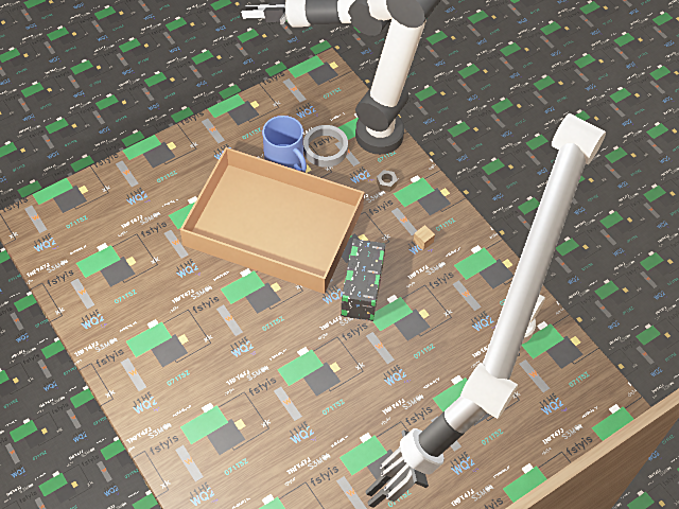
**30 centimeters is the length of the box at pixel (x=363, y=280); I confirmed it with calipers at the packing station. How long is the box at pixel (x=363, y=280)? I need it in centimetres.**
30 centimeters

